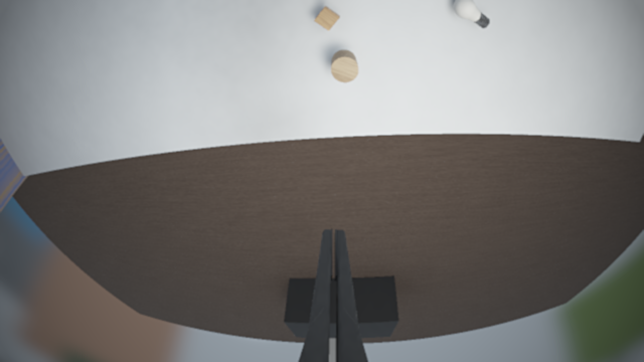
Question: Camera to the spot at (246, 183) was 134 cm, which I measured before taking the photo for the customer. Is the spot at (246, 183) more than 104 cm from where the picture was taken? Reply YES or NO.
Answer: YES

